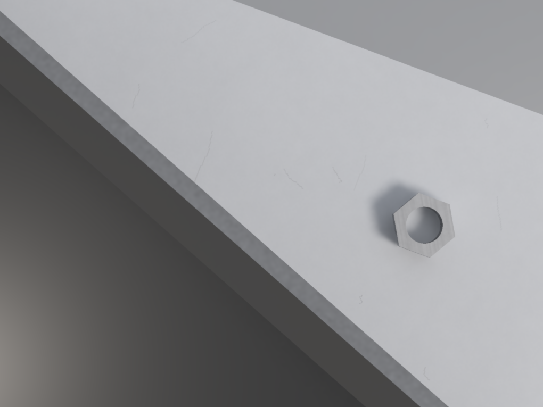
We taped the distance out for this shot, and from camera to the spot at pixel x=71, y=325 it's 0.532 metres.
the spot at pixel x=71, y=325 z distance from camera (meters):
0.532
